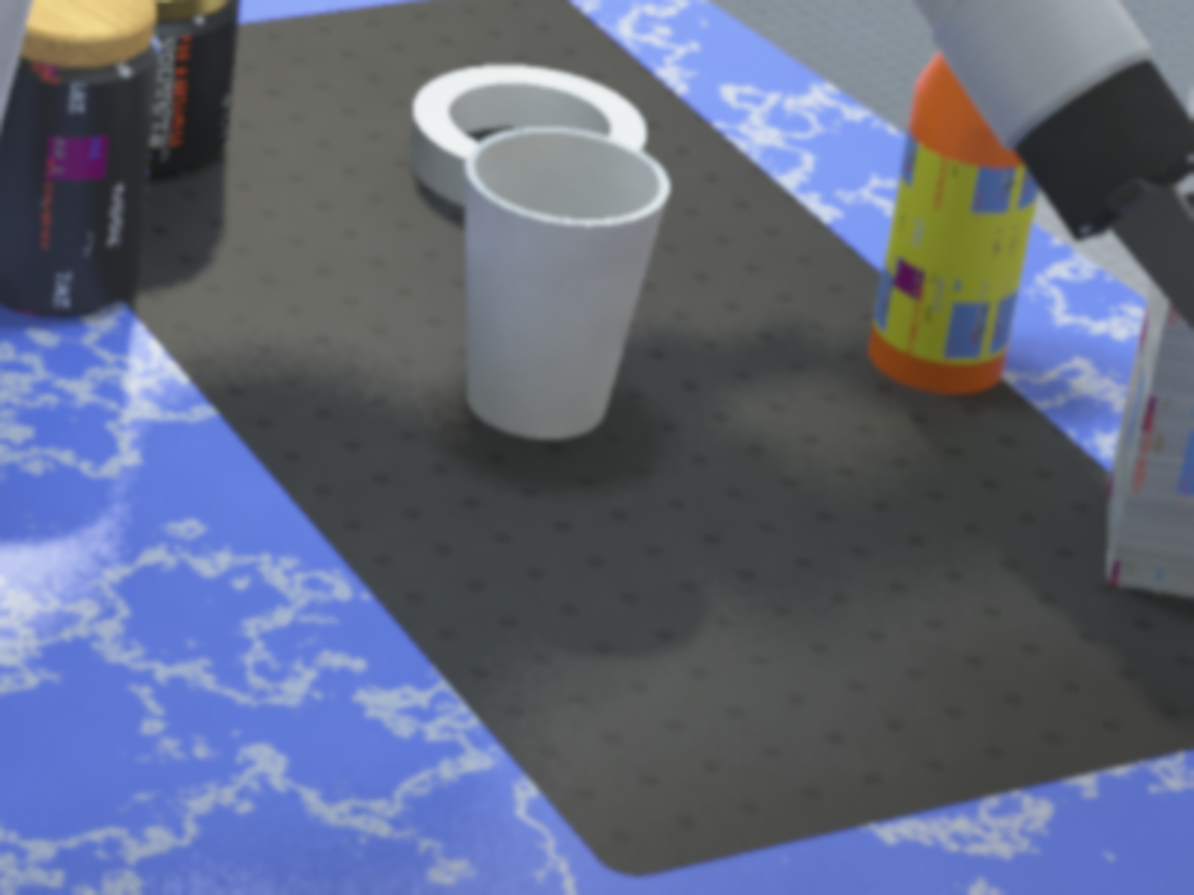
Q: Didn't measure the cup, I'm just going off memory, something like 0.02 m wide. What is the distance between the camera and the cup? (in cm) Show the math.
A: Actual size: about 7.1 cm
Edges: (467, 283), (640, 283)
Size in pixels = 640 - 467 = 173 px
Focal length: about 4410 px
Distance from the camera = focal length * actual size / size in pixels = 4410 * 7.1 / 173 = 181.0 cm
